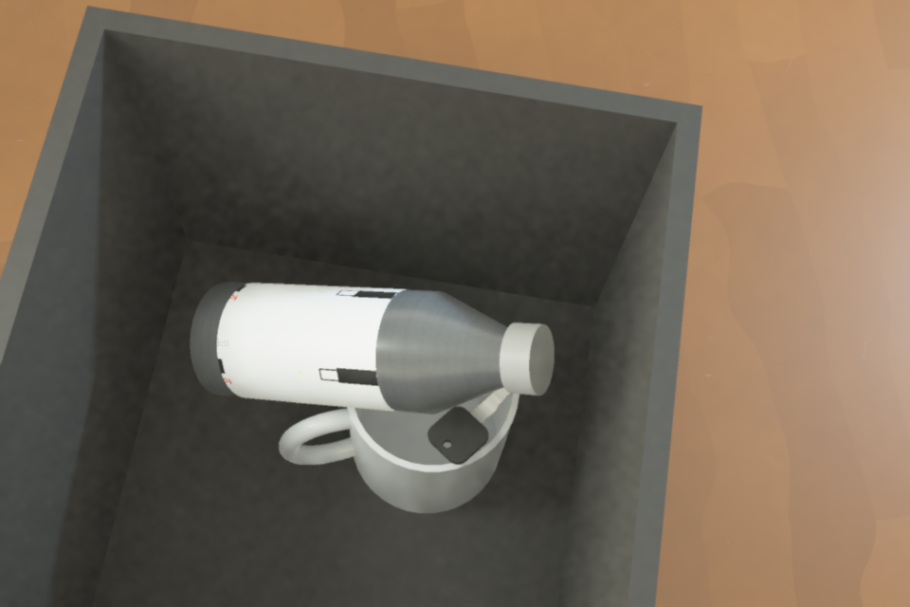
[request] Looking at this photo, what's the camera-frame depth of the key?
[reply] 56.1 cm
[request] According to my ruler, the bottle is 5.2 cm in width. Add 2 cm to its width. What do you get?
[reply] 7.2 cm
